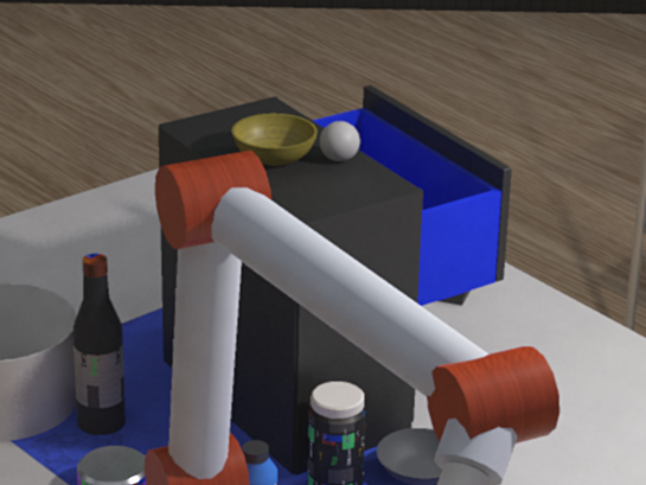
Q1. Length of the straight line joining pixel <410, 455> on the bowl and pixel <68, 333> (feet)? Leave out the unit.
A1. 1.5

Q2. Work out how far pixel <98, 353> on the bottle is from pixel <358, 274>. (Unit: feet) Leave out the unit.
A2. 2.1

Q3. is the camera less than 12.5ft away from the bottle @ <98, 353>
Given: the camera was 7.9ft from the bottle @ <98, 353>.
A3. yes

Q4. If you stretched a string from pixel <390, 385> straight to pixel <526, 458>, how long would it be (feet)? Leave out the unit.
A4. 0.6

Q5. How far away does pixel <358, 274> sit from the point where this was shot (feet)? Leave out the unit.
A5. 6.1

